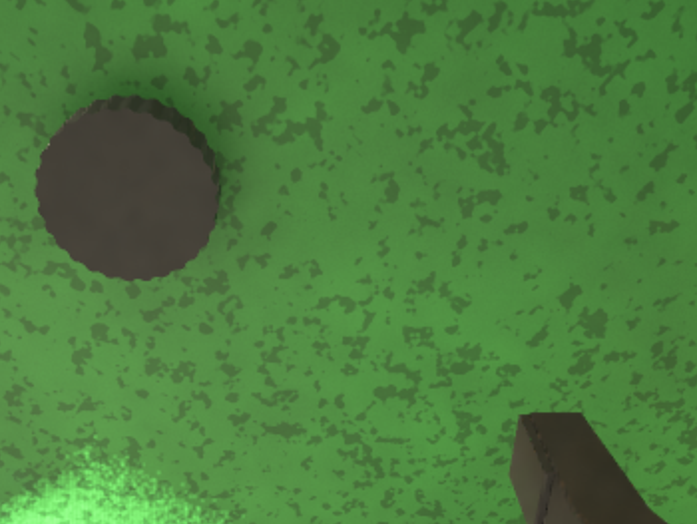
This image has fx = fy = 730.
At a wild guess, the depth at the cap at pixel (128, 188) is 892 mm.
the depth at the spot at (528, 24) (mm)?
~211 mm
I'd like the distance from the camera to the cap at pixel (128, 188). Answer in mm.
~202 mm
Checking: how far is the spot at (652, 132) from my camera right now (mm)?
~228 mm
